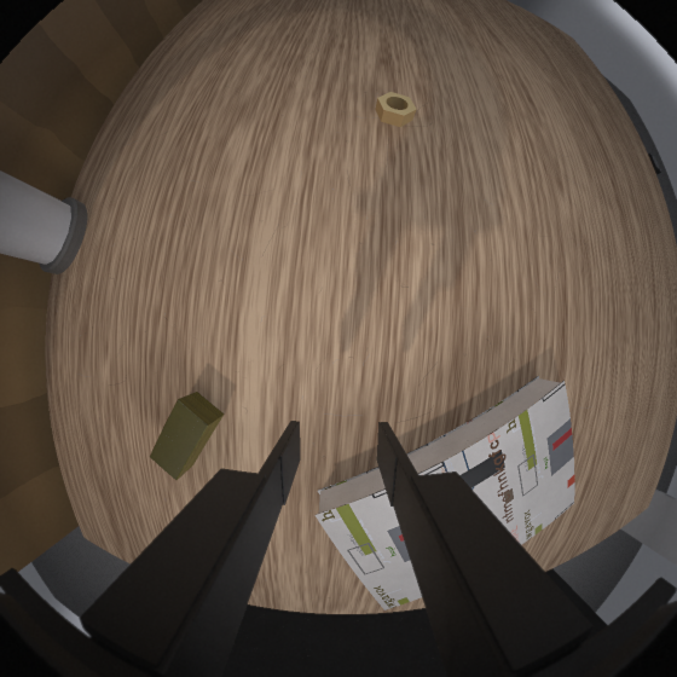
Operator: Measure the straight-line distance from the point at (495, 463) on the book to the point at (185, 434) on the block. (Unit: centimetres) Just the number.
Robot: 22.2
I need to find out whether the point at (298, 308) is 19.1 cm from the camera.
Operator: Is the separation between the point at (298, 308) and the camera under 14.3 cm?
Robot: no
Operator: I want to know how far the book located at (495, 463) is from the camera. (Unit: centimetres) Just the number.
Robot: 16.1
